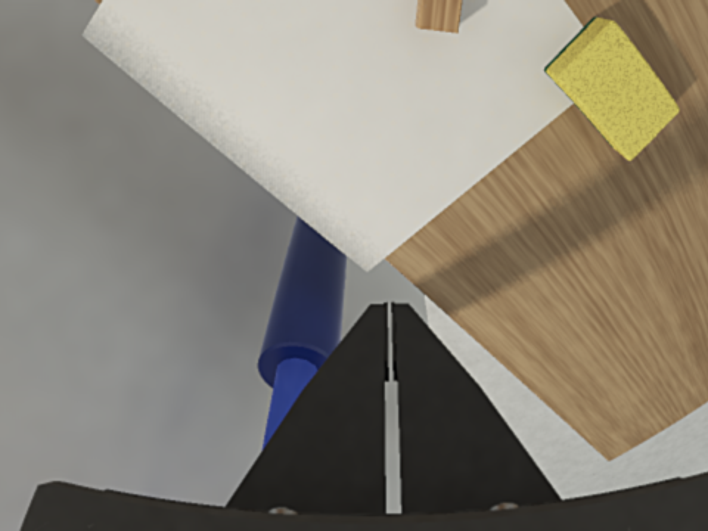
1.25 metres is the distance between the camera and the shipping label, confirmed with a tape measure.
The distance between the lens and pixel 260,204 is 1.01 metres.
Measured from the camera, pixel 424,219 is 0.41 metres away.
